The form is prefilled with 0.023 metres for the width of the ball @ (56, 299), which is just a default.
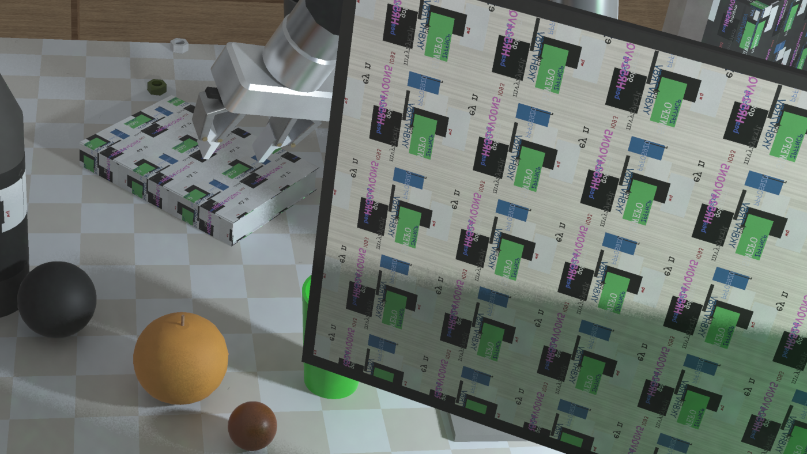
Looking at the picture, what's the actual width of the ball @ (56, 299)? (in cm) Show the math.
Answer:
Depth: about 111.2 cm
Endpoints: (17, 299), (96, 299)
Size in the image = 96 - 17 = 79 px
Focal length: about 1300 px
True size = depth * size in the image / focal length = 111.2 * 79 / 1300 = 6.8 cm
